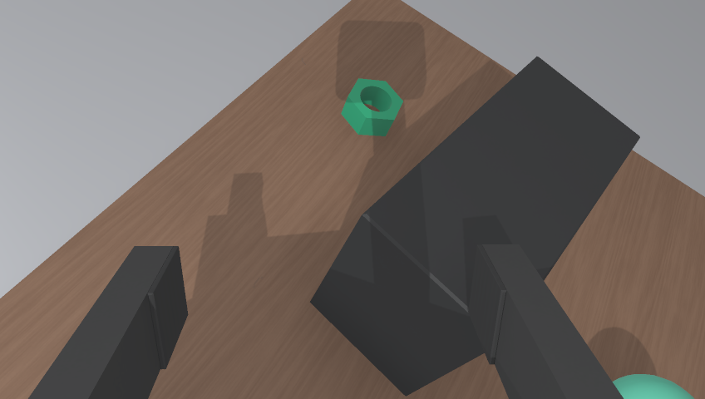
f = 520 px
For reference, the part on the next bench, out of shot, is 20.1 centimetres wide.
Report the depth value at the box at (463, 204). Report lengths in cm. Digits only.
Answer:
15.9
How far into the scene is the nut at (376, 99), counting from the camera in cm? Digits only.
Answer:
27
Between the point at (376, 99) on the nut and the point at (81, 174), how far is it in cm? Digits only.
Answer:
14.3
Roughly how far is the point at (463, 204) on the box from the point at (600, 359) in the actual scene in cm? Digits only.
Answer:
12.7
